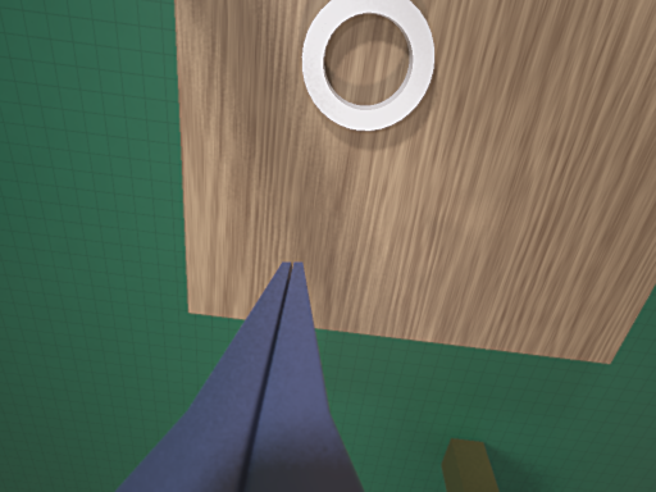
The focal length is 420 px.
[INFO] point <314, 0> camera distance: 35.7 cm
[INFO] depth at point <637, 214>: 43.2 cm
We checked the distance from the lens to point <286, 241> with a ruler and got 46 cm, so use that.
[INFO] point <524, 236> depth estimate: 44.5 cm
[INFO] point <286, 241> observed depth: 46 cm
